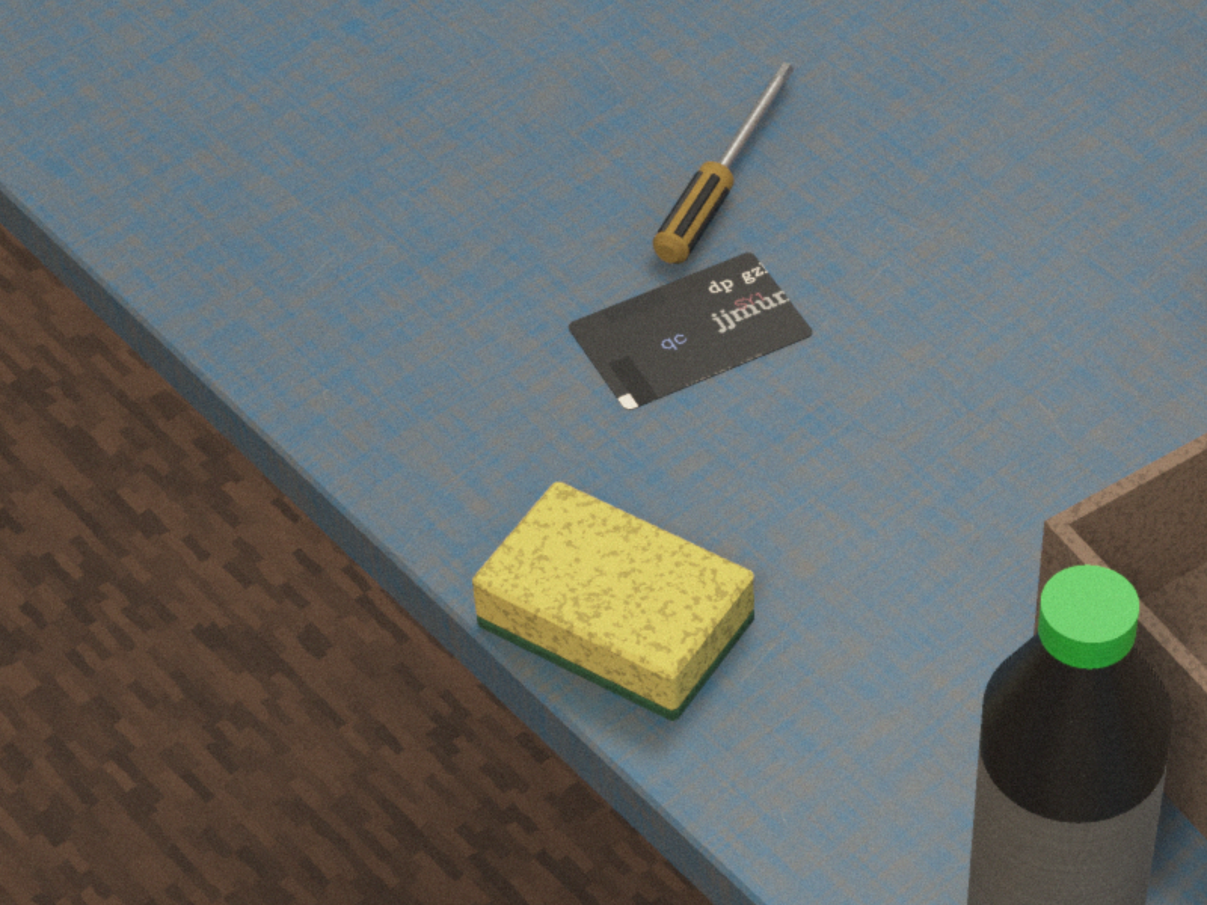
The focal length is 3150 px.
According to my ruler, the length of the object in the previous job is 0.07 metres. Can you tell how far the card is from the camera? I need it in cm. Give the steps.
True size ≈ 8.5 cm
Edge pixels: (596, 368), (781, 292)
Size in the image = sqrt((781 - 596)^2 + (368 - 292)^2) = 200 px
Depth = focal length * true size / size in the image = 3150 * 8.5 / 200 = 133.9 cm
